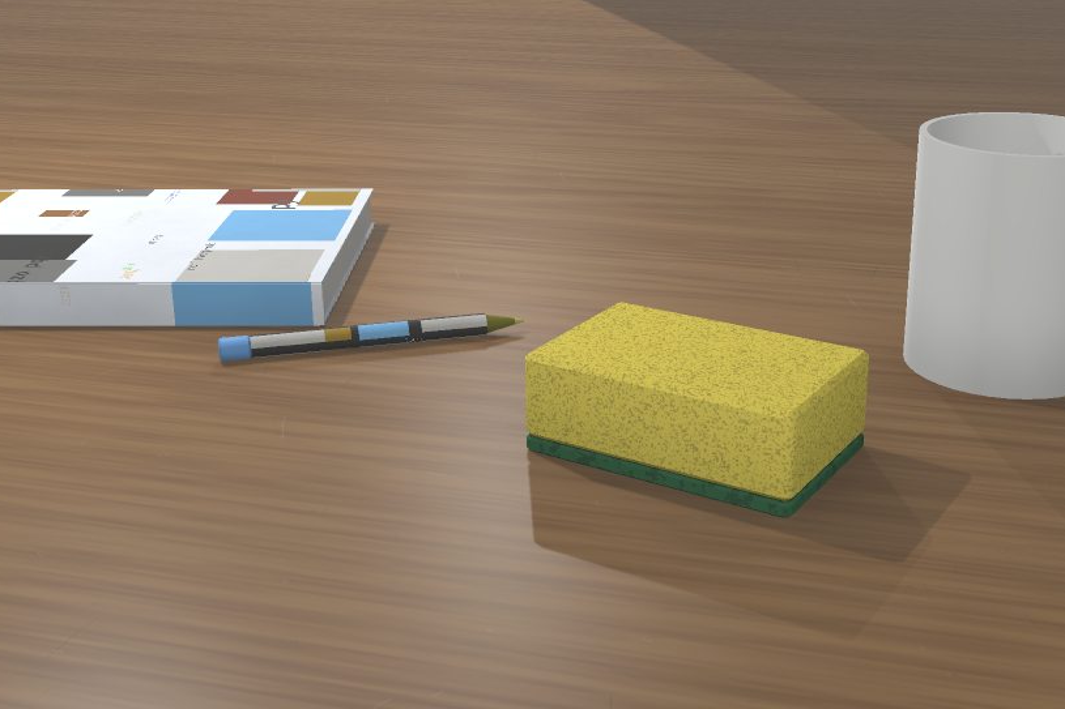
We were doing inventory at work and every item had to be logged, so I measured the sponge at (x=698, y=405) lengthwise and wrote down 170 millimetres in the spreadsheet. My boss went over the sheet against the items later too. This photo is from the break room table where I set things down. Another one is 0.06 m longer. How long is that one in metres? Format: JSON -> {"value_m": 0.23}
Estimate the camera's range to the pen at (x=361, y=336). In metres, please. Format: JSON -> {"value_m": 0.864}
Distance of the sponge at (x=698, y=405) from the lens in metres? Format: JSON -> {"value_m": 0.671}
